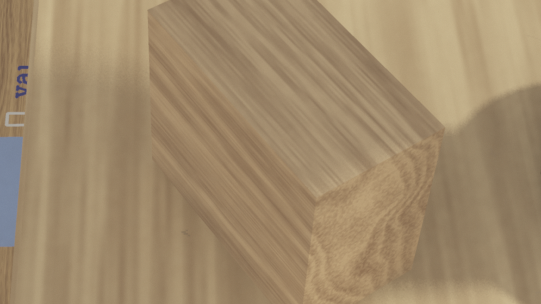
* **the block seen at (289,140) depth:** 32.2 centimetres
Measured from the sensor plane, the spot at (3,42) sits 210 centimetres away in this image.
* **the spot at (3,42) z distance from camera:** 210 centimetres
